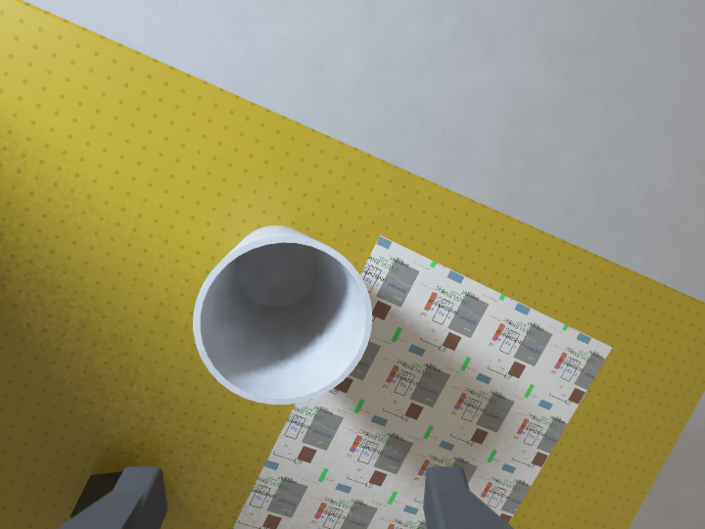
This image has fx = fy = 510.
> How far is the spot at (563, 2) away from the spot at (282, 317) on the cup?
0.942 m
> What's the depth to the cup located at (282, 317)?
0.318 m
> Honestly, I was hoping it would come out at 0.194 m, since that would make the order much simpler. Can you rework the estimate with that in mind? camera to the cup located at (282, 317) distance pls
0.318 m
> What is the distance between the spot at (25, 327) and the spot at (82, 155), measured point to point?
0.113 m
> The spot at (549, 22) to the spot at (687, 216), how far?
0.533 m
